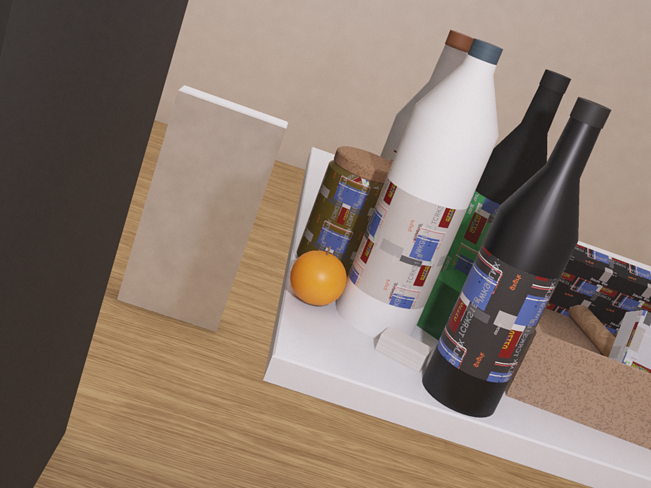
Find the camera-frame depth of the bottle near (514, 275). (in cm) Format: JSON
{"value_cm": 73}
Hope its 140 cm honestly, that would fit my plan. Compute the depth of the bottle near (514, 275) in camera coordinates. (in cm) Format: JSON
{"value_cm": 73}
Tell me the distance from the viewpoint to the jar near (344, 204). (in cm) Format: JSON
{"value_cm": 93}
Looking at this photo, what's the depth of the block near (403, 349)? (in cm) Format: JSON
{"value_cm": 82}
